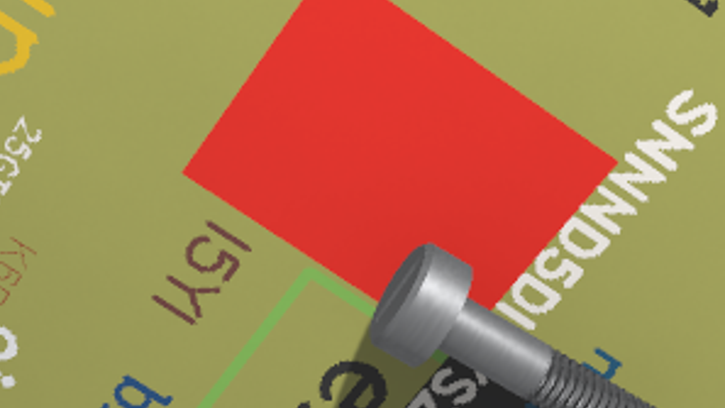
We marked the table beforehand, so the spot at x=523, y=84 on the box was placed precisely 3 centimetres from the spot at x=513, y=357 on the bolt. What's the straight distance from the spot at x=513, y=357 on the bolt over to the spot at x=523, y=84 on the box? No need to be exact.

3 centimetres, as you mentioned.

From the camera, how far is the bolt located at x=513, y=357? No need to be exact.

The depth is 15 centimetres.

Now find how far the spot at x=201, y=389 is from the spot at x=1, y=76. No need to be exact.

It comes to 4 centimetres.

